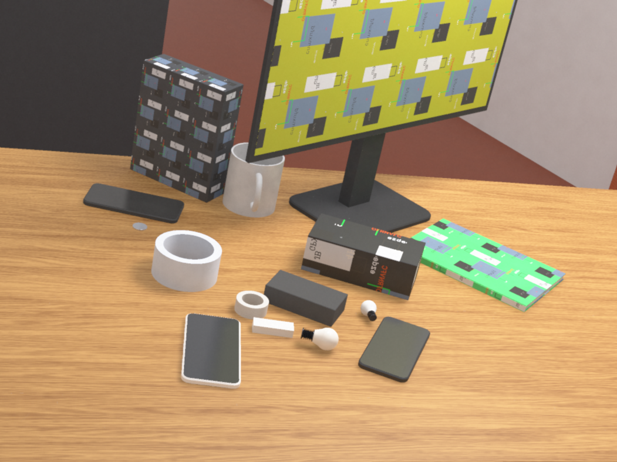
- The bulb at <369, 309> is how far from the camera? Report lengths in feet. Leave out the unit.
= 5.5
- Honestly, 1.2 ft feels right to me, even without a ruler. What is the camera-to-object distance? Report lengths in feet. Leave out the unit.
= 5.5
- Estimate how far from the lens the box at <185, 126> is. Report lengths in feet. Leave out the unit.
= 6.2
